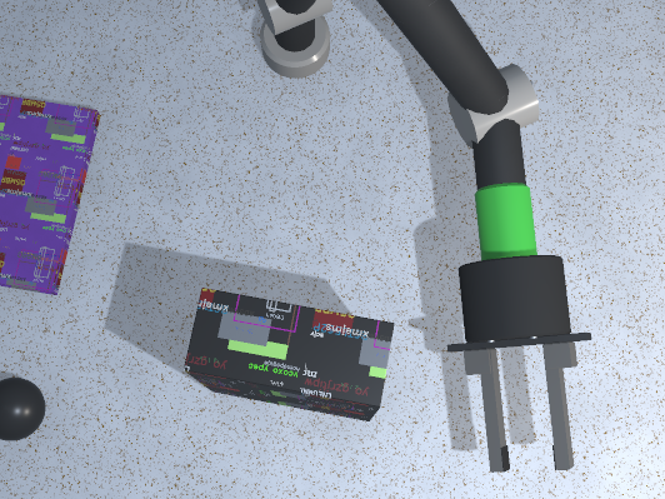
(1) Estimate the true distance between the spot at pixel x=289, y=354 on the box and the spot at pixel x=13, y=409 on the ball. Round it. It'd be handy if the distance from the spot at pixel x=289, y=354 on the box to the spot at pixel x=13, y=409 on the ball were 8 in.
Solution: 11 in
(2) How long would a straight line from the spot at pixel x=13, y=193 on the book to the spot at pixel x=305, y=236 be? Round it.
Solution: 11 in
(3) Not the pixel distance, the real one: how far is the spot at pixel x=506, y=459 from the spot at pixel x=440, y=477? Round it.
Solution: 5 in
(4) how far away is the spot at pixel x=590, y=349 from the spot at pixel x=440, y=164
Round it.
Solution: 9 in
